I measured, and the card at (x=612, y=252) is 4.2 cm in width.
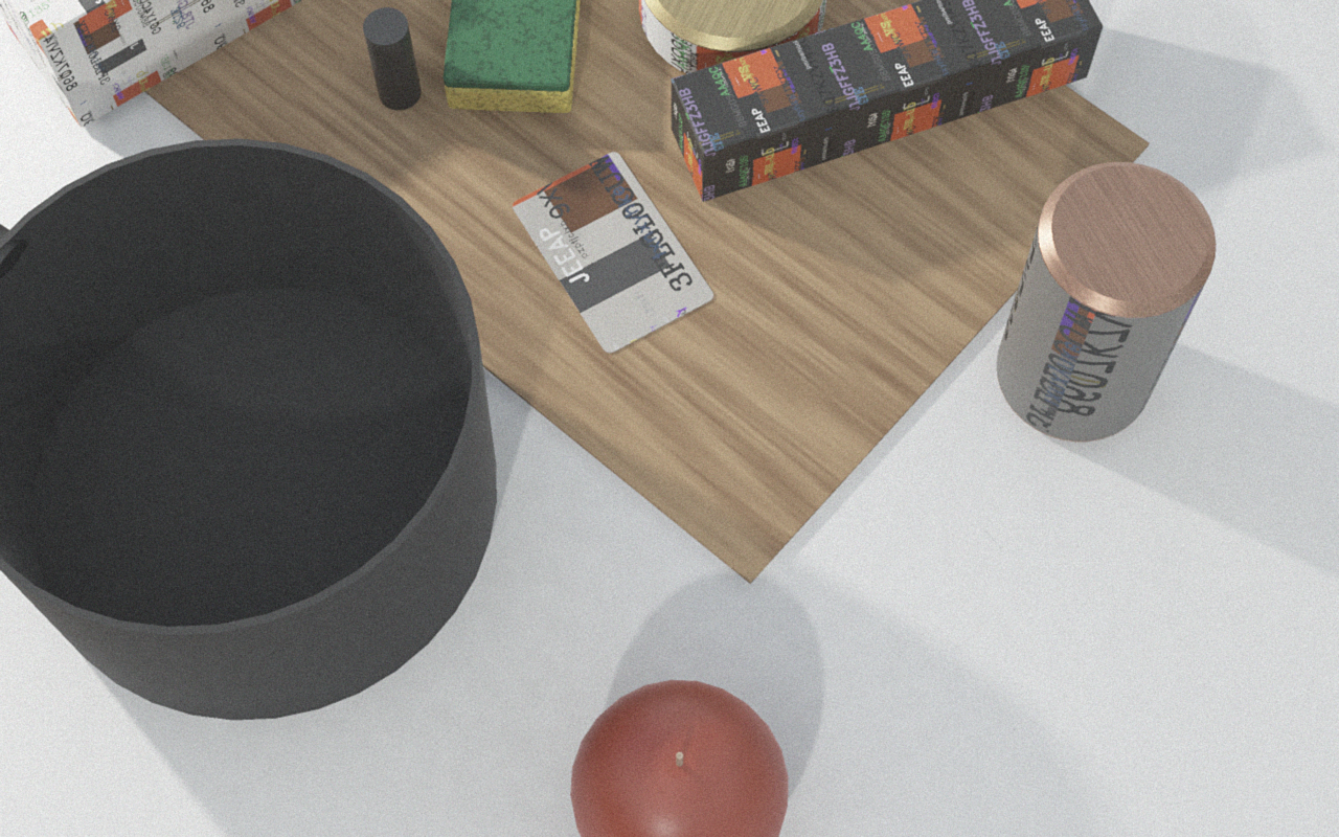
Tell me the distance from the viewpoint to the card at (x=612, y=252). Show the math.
Real span ≈ 4.2 cm (given)
Opposite edges: (561, 284), (662, 219)
Span in pixels = √((662 − 561)² + (284 − 219)²) = 120 px
Focal length ≈ 2090 px
Depth = focal length × real span / span in pixels = 2090 × 4.2 / 120 = 73.2 cm
